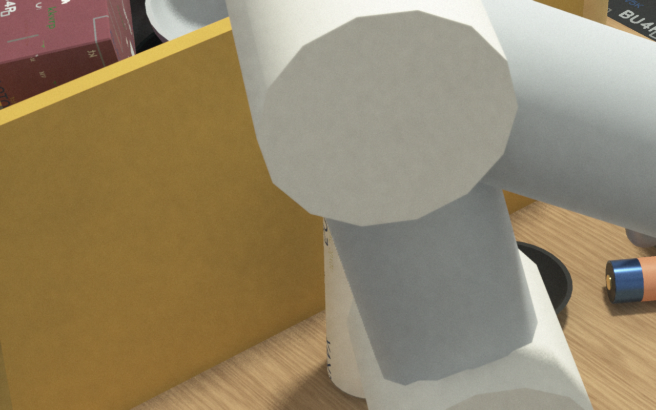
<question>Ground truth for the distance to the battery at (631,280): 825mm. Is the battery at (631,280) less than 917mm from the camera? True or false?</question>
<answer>True.</answer>
